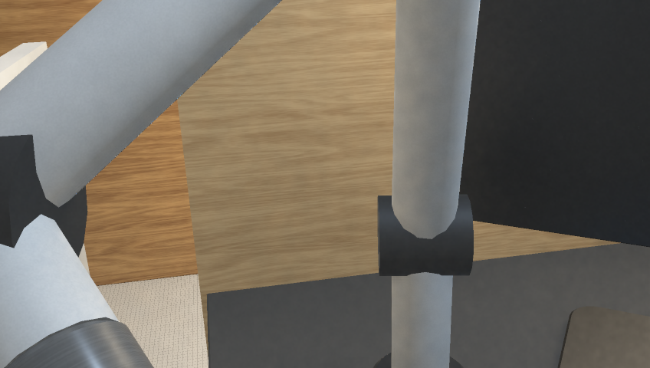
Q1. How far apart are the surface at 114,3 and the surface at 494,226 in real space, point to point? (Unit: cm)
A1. About 66.1 cm

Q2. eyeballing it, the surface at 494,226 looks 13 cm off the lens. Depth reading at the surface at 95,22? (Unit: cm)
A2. About 23.2 cm

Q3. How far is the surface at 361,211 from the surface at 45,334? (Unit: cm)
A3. About 59.6 cm

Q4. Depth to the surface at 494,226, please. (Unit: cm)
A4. About 81.6 cm

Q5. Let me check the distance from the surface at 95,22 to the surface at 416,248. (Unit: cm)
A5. About 27.3 cm

